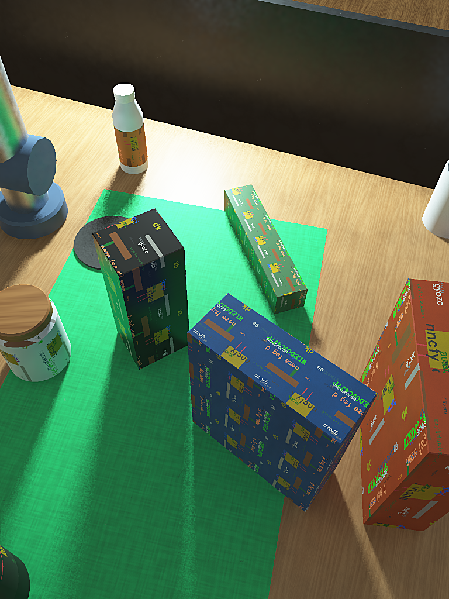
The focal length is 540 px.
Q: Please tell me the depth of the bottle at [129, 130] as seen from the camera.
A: 821 millimetres
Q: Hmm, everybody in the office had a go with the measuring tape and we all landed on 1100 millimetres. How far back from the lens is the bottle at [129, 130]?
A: 1100 millimetres
